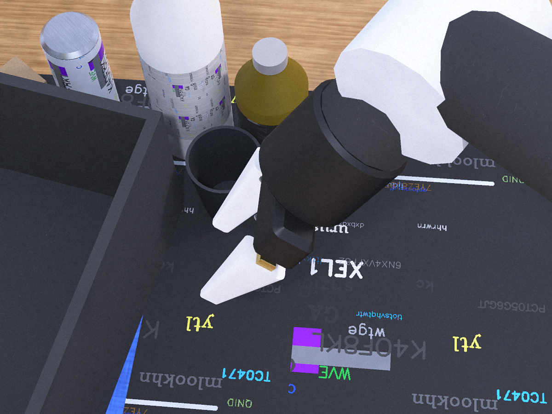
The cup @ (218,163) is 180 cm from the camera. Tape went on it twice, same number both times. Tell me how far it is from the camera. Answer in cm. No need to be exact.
180 cm
